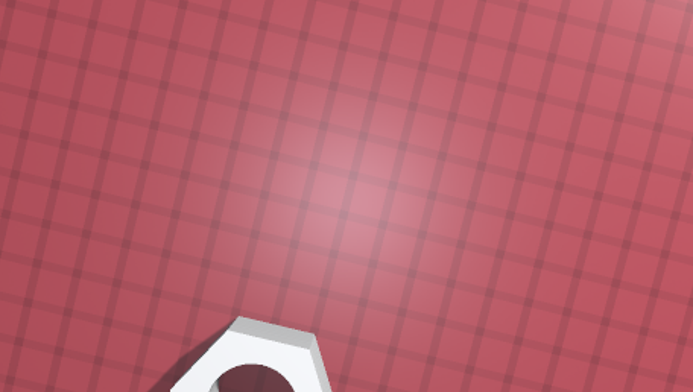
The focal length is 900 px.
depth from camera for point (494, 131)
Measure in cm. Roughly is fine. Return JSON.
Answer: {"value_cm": 26}
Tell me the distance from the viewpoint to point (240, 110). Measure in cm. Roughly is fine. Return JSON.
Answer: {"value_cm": 26}
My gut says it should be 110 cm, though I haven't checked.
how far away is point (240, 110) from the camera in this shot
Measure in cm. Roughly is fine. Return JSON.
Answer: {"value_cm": 26}
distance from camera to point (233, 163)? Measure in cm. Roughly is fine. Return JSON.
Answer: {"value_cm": 26}
